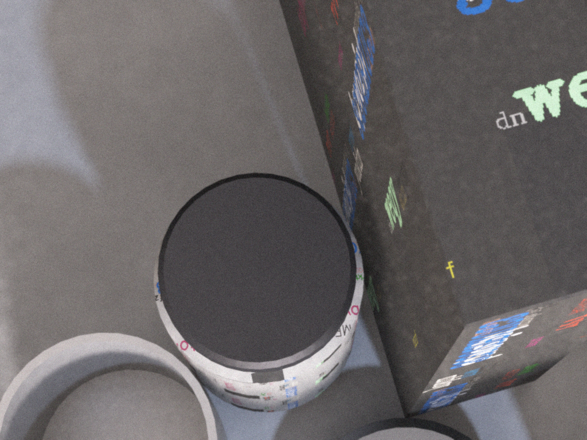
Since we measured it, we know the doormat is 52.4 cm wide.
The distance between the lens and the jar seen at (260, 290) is 61.3 cm.
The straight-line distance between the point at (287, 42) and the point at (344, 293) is 19.6 cm.
